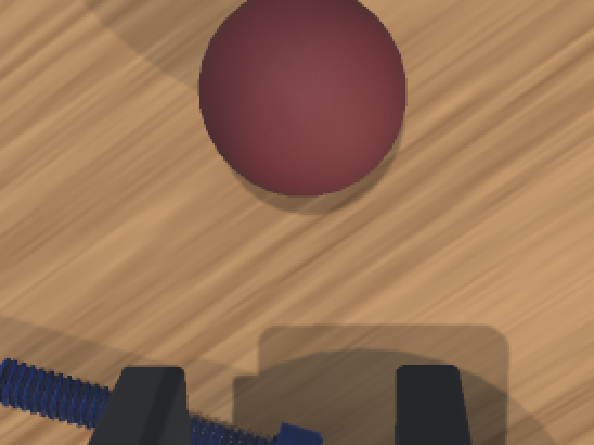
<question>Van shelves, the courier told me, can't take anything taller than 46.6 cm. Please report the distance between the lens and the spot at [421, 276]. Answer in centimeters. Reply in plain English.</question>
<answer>The scene depth at the spot at [421, 276] is 26.4 cm.</answer>
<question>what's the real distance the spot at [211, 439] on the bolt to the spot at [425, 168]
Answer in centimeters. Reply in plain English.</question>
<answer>The segment joining the spot at [211, 439] on the bolt and the spot at [425, 168] has a length of 8.2 cm.</answer>
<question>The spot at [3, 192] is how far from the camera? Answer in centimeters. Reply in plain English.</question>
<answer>The depth of the spot at [3, 192] is 26.7 cm.</answer>
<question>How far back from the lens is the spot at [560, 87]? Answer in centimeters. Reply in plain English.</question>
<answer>The camera sees the spot at [560, 87] at a depth of 24.9 cm.</answer>
